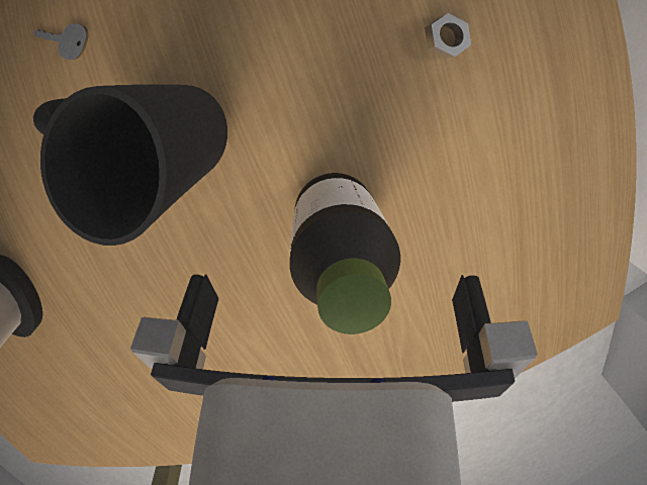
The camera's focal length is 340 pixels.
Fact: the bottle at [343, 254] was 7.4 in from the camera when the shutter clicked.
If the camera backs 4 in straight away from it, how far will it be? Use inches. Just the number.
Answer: 11.4
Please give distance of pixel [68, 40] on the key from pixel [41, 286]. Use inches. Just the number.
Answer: 11.6
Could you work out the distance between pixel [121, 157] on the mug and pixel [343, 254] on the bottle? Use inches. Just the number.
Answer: 7.7
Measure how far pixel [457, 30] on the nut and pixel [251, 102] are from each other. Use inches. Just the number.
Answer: 7.4
